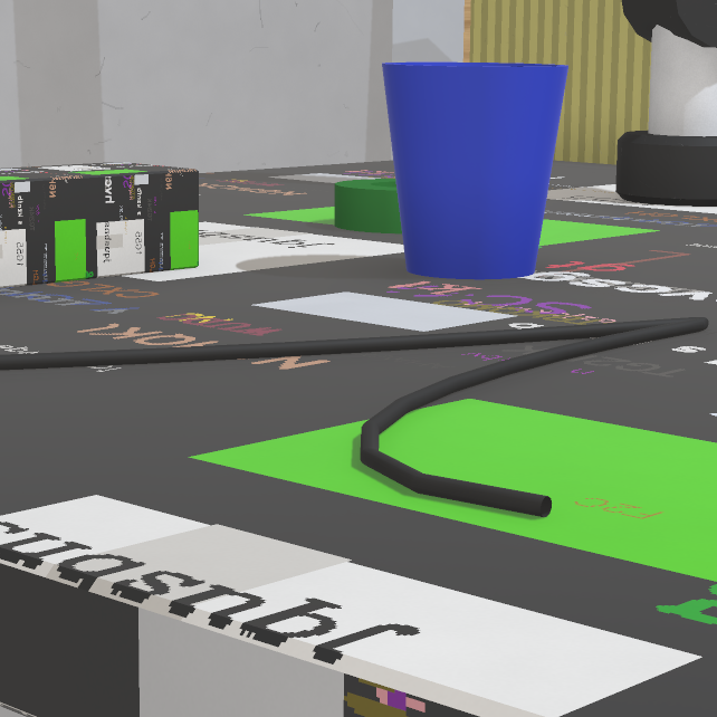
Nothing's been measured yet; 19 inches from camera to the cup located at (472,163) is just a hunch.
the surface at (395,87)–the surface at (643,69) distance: 23 inches
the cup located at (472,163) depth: 27 inches
